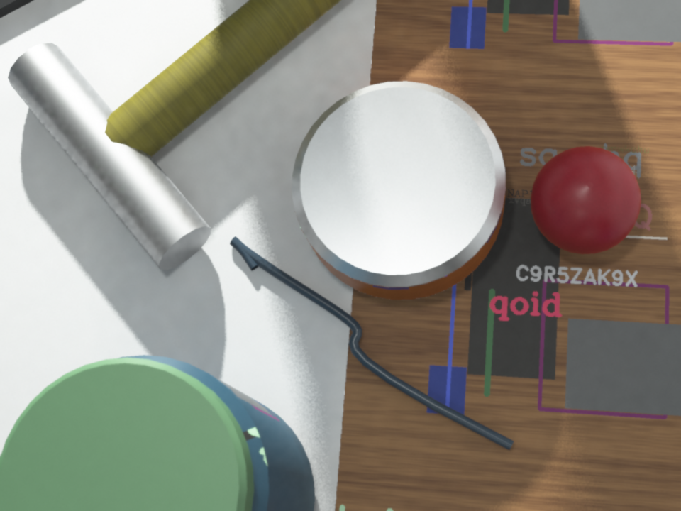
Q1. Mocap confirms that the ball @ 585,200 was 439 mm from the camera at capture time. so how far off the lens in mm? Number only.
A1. 439

